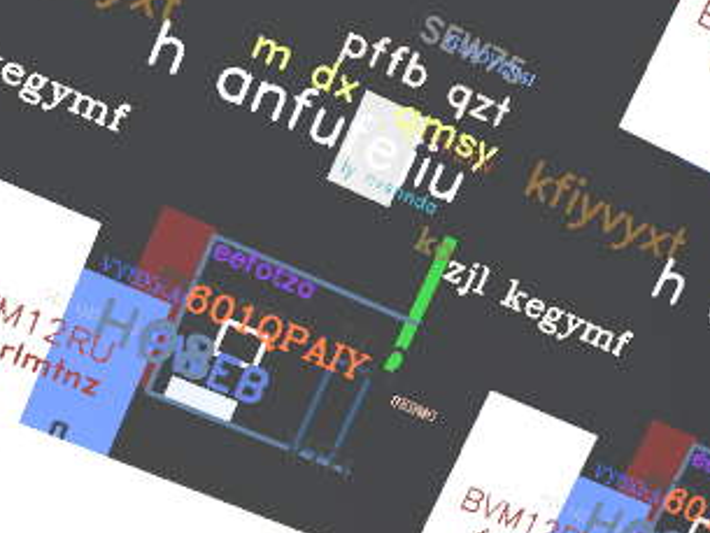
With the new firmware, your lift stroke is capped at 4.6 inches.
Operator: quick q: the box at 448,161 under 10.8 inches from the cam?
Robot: Yes
